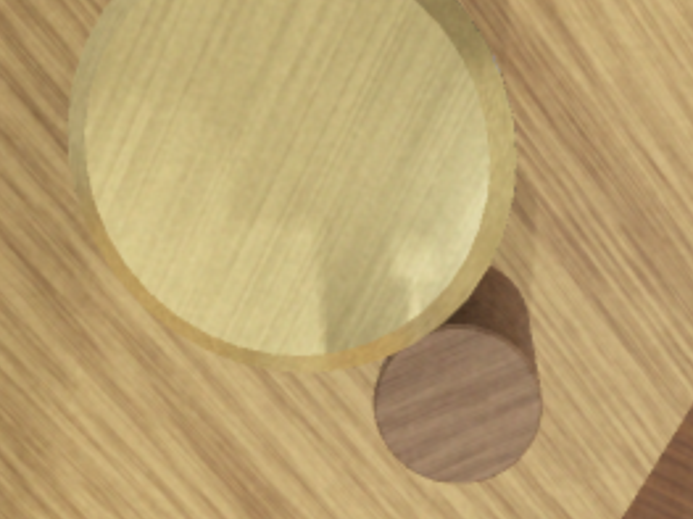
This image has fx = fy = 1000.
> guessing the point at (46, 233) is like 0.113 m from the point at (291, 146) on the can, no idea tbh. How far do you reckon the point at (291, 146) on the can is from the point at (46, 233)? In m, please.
Roughly 0.155 m.
